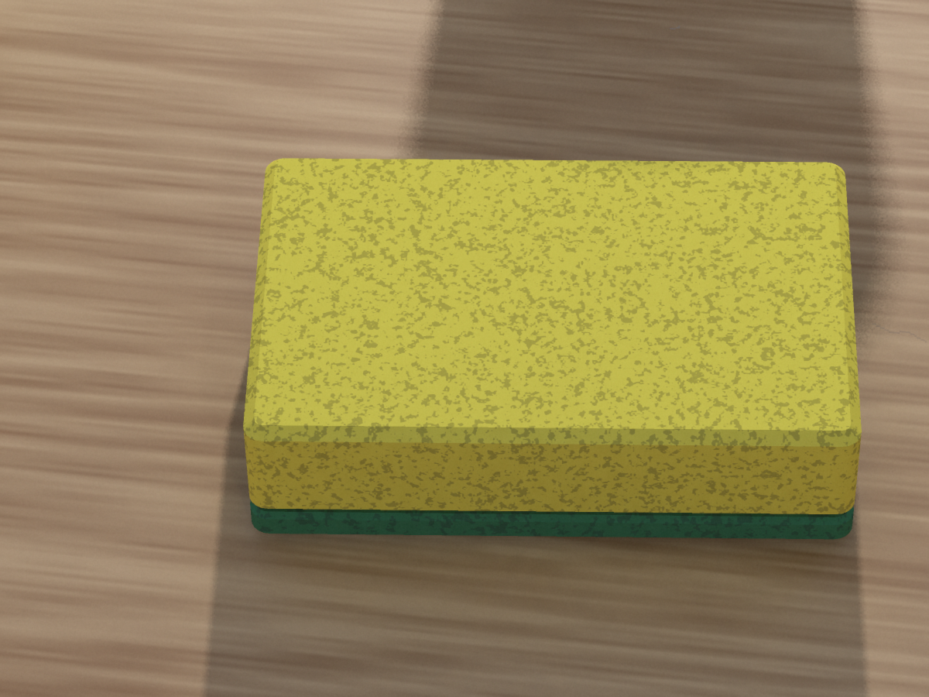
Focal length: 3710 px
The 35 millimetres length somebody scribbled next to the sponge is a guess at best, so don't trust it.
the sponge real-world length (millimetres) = 108
